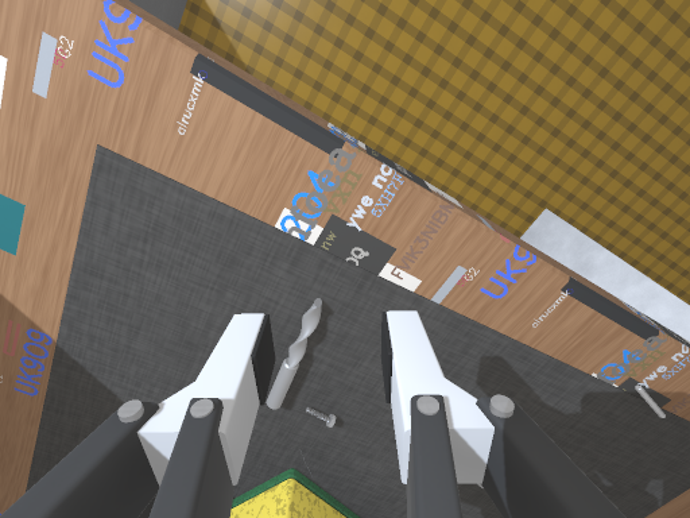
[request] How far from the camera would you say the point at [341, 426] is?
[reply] 22.7 cm.
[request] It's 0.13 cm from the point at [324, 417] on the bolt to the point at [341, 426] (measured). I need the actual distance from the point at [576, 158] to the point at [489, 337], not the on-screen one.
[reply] 97 cm.
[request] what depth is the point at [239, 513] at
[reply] 24.5 cm.
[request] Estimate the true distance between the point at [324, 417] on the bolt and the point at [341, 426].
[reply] About 1.7 cm, going by the photo. Is 0.13 cm a typo?
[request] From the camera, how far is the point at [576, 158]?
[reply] 95.4 cm.
